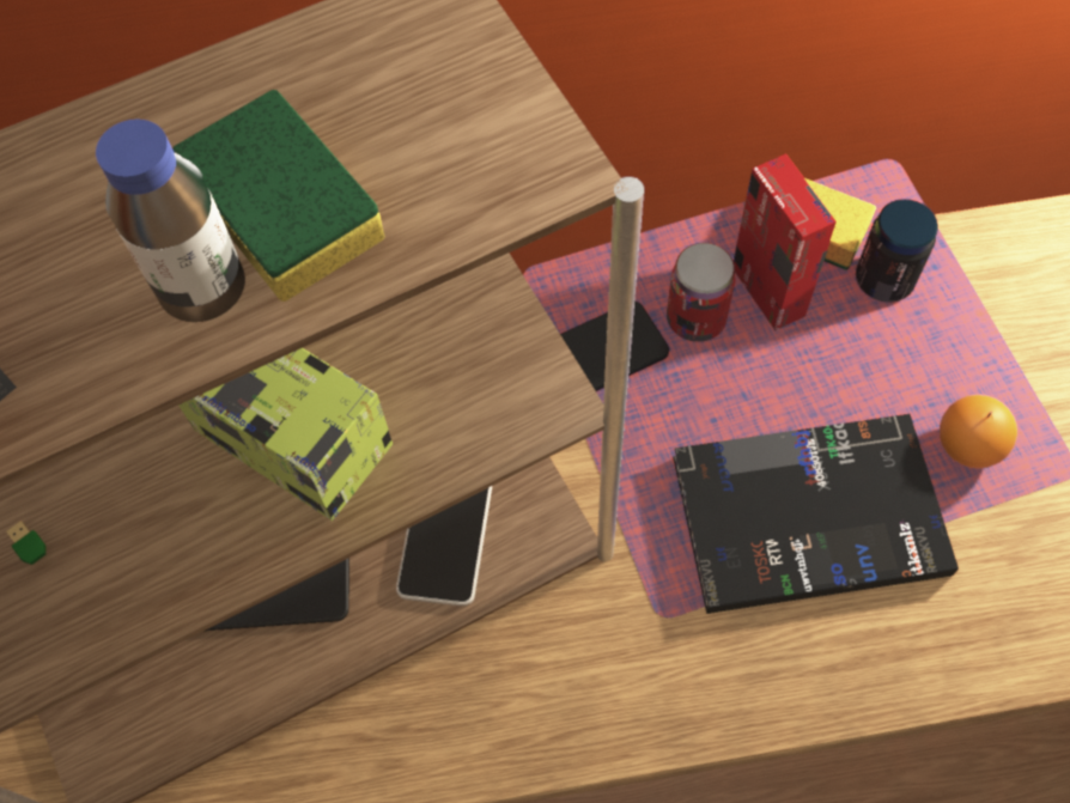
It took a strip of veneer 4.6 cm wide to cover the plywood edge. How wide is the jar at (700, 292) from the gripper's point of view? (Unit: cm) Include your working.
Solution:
Distance ≈ 118.4 cm
Edges: (670, 287), (732, 297)
Apparent span = √((732 - 670)² + (297 - 287)²) = 63 px
Focal length ≈ 1250 px
Real span = distance · apparent span / focal length = 118.4 · 63 / 1250 = 6.0 cm
